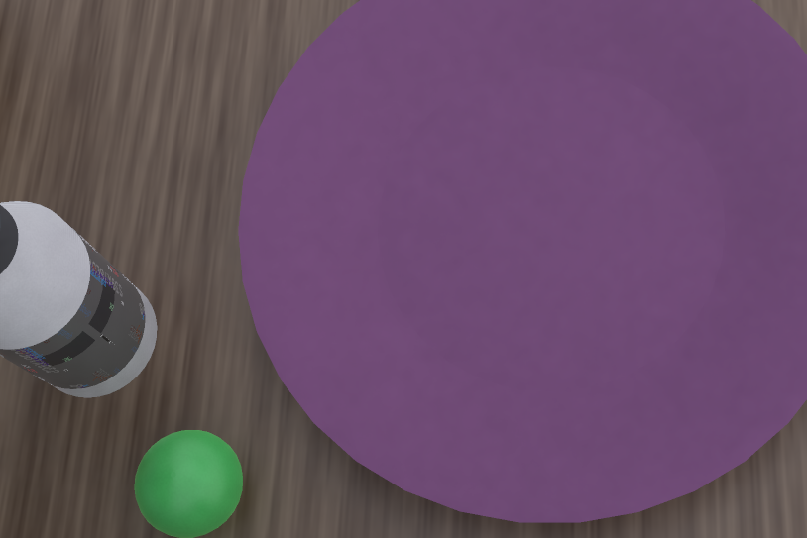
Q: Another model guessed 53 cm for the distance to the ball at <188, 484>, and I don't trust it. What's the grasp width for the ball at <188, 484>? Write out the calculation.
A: Distance ≈ 45.7 cm
Endpoints: (135, 484), (242, 484)
Apparent span = 242 - 135 = 107 px
Focal length ≈ 1270 px
Real span = distance · apparent span / focal length = 45.7 · 107 / 1270 = 3.9 cm
